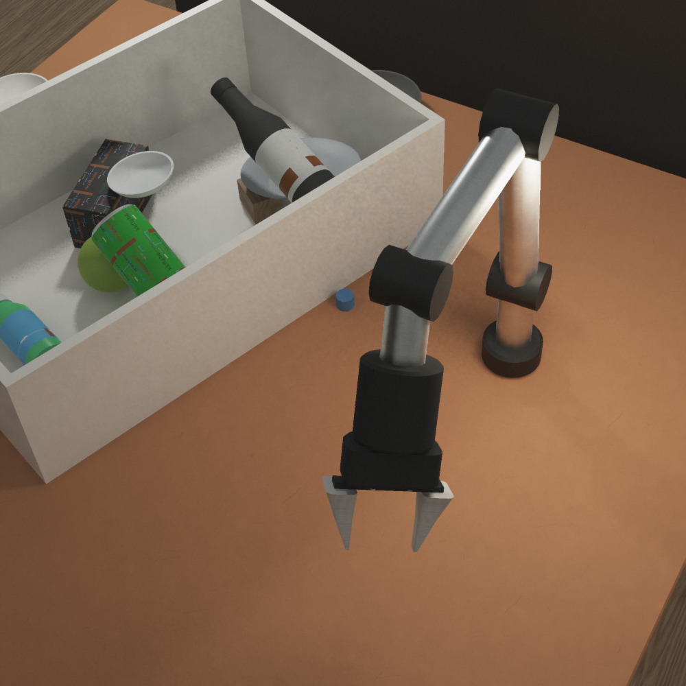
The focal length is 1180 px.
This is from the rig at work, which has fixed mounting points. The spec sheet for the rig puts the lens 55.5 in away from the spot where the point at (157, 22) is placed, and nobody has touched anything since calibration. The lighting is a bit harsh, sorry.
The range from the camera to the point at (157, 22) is 55.5 in.
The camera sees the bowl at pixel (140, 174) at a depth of 45 in.
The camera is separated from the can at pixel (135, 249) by 40.8 in.
